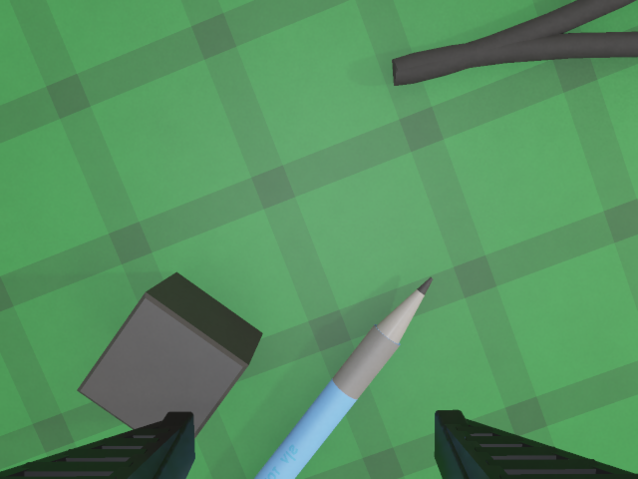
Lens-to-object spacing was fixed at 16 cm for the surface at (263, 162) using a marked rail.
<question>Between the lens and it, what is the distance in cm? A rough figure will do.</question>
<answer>16 cm</answer>
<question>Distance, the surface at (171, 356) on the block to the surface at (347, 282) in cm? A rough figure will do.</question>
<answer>5 cm</answer>
